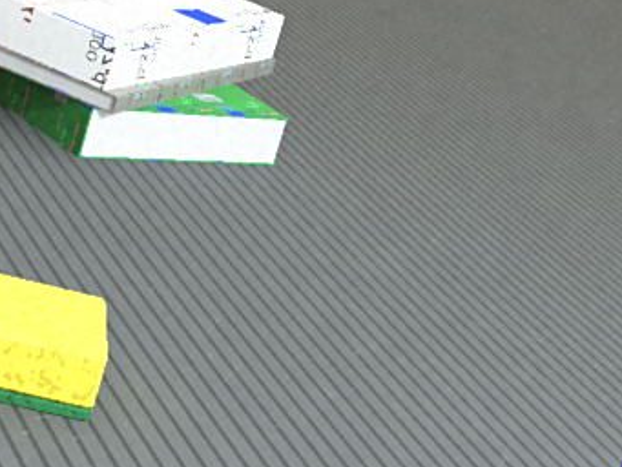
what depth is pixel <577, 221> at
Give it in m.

1.479 metres

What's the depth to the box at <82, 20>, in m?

1.268 metres

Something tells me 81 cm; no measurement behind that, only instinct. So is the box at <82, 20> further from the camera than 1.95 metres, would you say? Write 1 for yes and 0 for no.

0

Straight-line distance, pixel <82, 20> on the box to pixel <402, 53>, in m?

0.62 metres

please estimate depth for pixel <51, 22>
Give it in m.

1.262 metres

